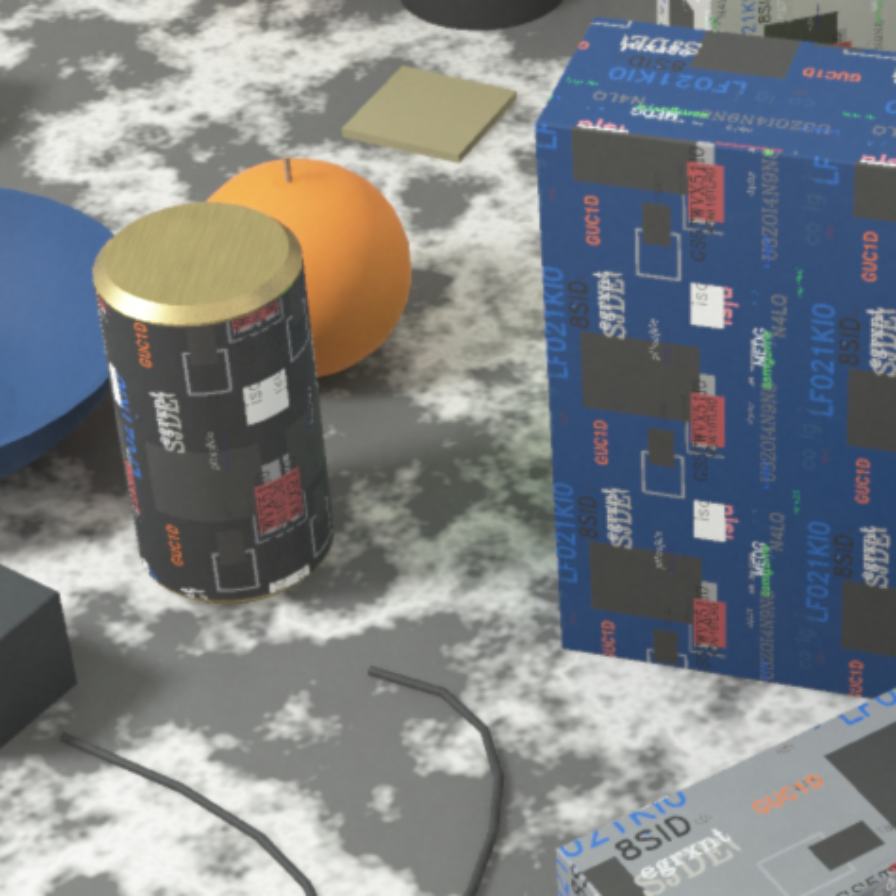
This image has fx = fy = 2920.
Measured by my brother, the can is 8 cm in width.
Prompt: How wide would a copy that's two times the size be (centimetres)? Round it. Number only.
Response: 16

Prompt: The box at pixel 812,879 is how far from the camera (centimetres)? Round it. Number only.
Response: 98

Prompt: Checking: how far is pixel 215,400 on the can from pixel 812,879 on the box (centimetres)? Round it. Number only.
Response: 32

